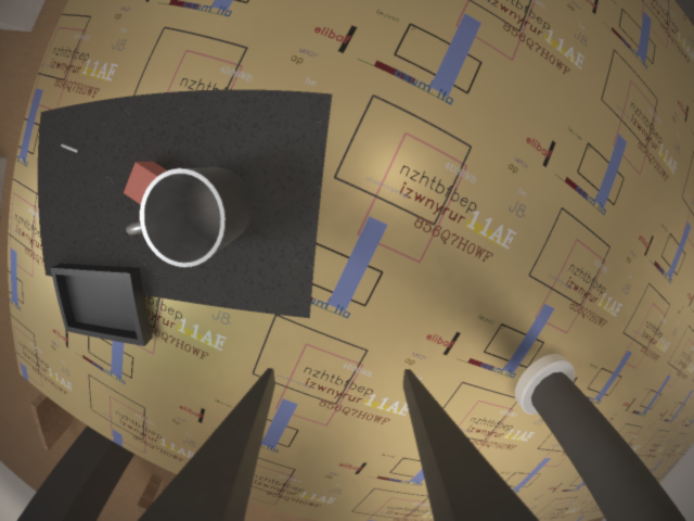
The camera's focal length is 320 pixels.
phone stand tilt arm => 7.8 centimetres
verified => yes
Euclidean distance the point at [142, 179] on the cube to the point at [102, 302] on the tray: 18 centimetres
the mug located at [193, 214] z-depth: 29 centimetres
